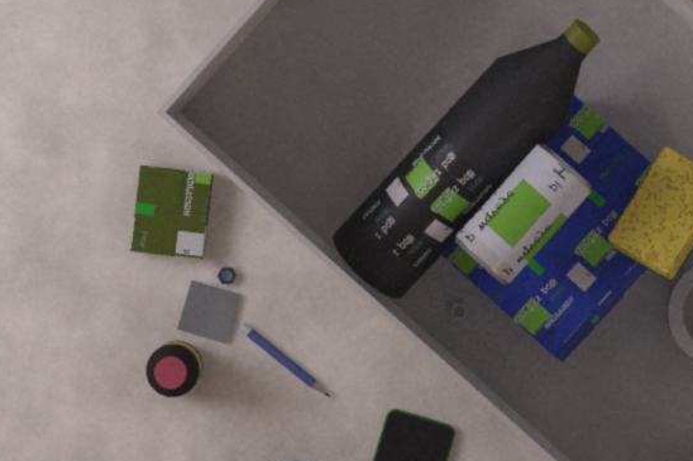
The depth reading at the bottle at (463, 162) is 3.93 meters.
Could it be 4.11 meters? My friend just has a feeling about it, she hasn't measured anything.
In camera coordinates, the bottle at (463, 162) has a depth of 3.93 meters.
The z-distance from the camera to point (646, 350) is 4.1 meters.
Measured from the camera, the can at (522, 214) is 3.9 meters away.
